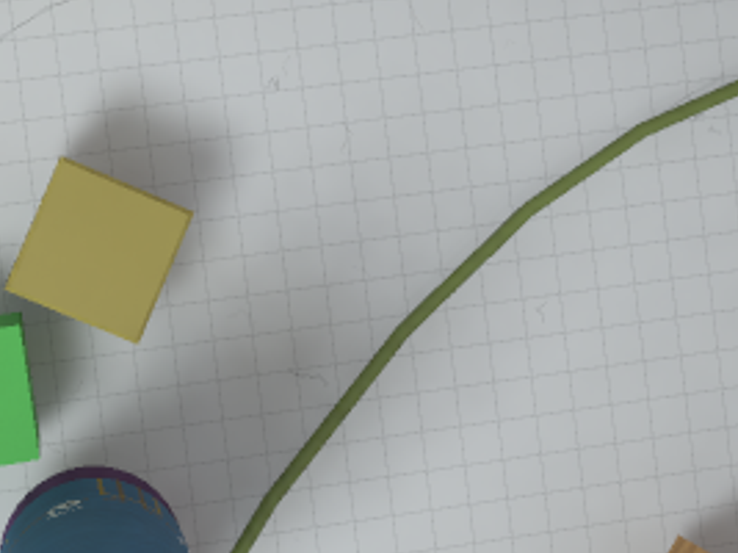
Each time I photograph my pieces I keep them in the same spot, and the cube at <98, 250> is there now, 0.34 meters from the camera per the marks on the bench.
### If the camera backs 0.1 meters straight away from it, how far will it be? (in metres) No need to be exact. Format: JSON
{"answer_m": 0.44}

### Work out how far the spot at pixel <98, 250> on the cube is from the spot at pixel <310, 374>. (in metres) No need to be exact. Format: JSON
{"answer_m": 0.08}

